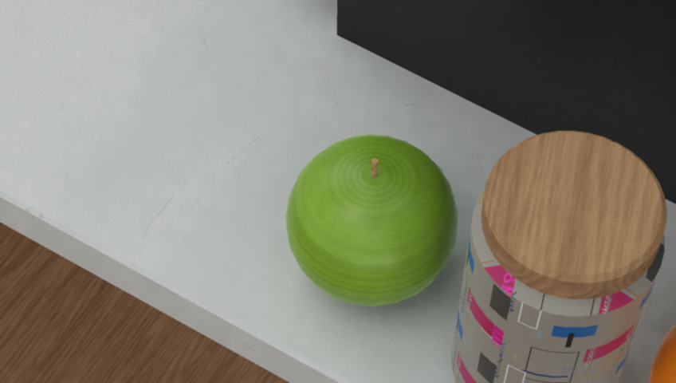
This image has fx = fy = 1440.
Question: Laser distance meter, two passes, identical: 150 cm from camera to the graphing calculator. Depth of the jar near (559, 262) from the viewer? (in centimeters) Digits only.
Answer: 48.9

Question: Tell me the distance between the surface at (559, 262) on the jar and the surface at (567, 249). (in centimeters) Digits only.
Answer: 0.6

